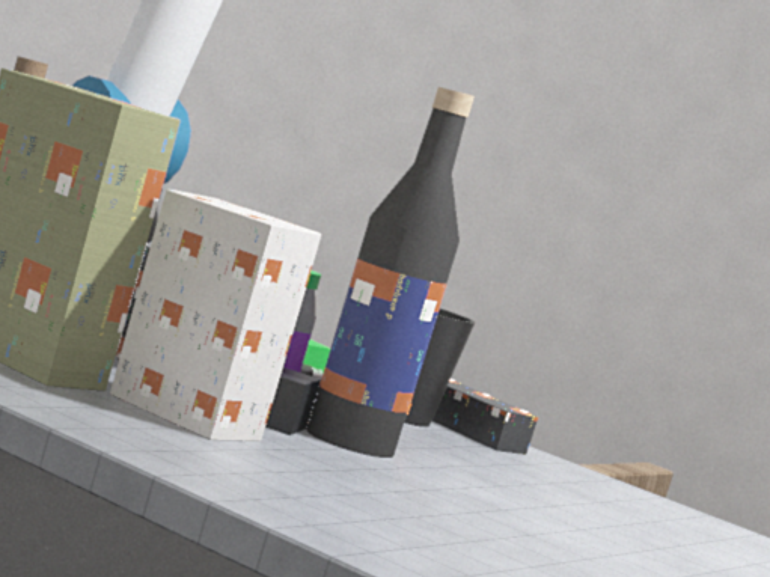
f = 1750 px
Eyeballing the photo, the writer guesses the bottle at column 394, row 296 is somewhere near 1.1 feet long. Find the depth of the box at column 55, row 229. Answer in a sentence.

The range from the camera to the box at column 55, row 229 is 4.4 feet.

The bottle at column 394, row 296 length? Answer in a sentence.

The longest visible dimension of the bottle at column 394, row 296 is 1 foot.

